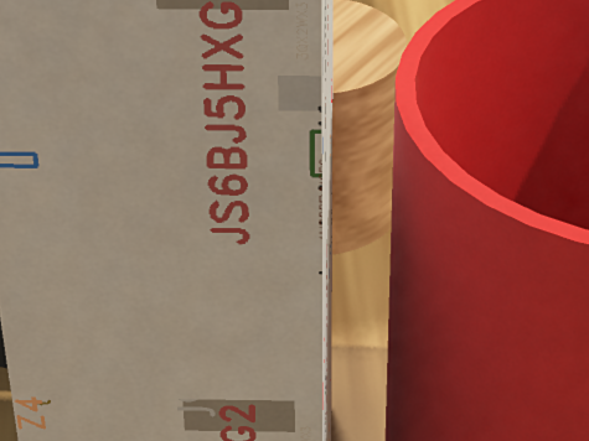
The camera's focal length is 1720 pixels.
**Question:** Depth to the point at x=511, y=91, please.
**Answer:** 29.7 cm

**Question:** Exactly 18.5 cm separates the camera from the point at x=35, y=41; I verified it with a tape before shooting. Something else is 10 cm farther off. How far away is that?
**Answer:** 28.5 cm

